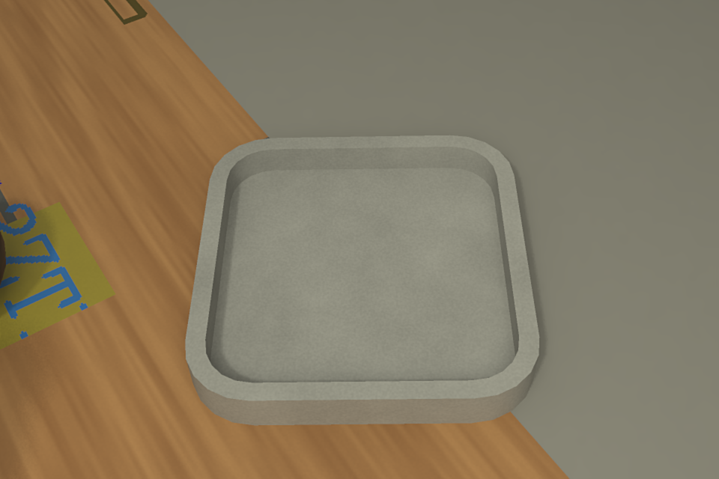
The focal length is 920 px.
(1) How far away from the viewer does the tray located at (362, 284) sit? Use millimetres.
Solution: 277 mm
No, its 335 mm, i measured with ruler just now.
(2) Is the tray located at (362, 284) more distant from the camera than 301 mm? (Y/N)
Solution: Y
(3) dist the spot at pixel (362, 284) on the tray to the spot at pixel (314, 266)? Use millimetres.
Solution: 20 mm
